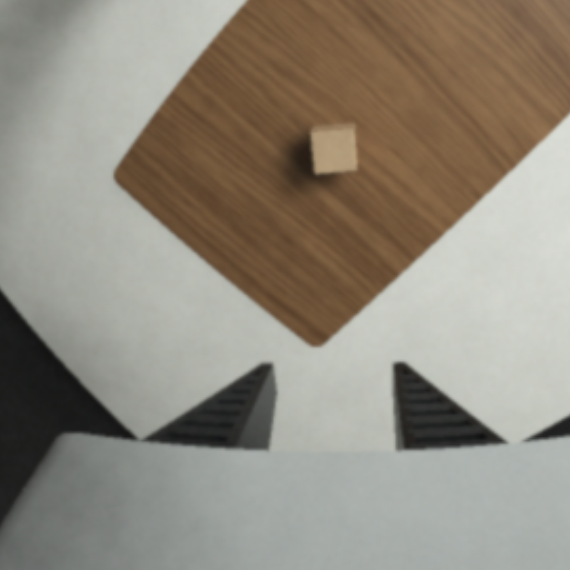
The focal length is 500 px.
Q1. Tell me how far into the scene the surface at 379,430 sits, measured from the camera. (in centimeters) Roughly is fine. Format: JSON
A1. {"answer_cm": 57}

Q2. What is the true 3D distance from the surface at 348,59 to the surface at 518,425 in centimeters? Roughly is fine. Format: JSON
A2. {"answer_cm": 45}

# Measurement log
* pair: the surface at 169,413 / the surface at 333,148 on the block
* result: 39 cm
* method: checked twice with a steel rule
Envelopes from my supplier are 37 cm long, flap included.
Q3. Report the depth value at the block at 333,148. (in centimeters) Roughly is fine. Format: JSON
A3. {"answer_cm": 40}

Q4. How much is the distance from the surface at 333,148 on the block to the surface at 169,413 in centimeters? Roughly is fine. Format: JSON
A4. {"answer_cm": 39}

